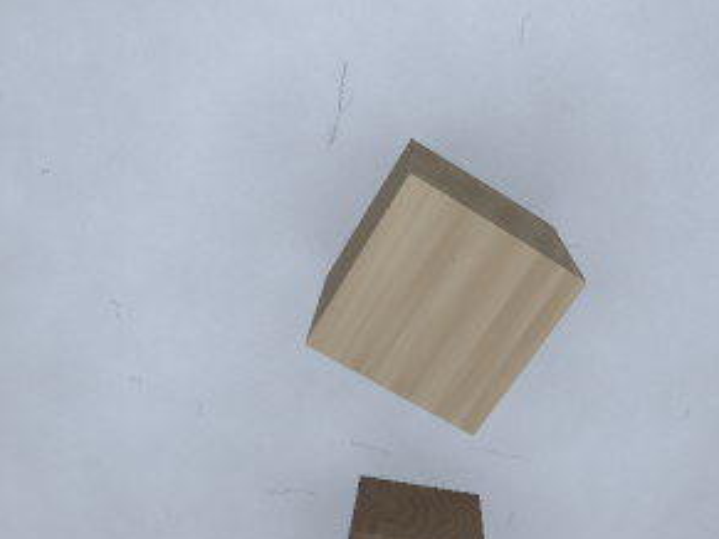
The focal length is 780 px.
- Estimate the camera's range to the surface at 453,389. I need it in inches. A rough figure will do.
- Approximately 5 in.
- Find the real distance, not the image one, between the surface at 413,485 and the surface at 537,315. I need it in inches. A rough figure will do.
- Approximately 3 in.
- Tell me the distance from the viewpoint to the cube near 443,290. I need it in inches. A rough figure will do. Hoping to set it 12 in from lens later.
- Approximately 5 in.
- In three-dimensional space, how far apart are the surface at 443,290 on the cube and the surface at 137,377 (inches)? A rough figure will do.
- Approximately 3 in.
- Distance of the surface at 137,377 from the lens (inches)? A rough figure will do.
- Approximately 7 in.
